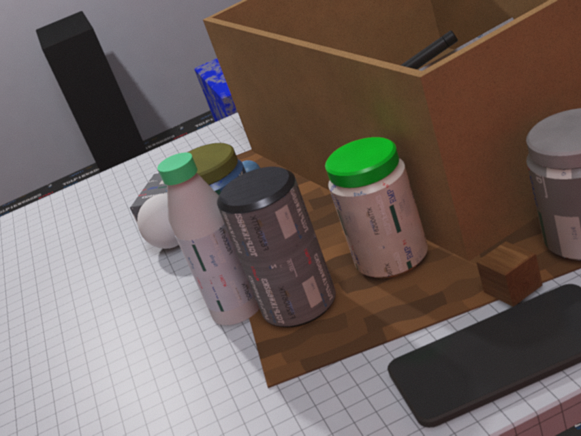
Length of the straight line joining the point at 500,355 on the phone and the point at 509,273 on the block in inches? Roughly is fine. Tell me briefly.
Somewhere around 3 inches.
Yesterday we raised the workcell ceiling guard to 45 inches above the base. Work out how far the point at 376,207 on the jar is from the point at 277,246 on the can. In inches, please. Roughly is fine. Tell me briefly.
Somewhere around 3 inches.
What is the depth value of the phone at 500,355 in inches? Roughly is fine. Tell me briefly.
Depth: 25 inches.
